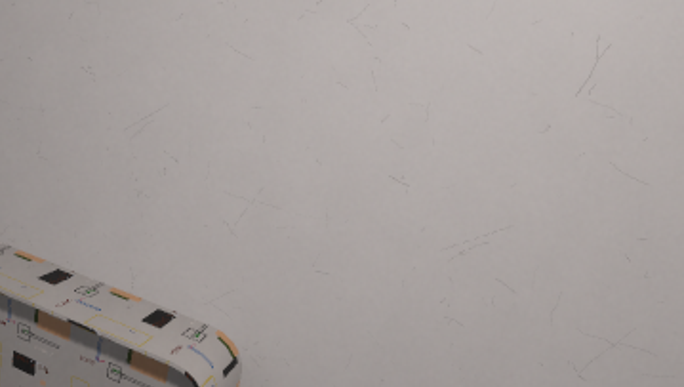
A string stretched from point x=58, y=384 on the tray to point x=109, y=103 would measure 16.8 cm.
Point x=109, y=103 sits 27.2 cm from the camera.
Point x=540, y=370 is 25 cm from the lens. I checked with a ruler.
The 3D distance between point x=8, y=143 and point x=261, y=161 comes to 14.7 cm.
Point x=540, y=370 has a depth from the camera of 25 cm.
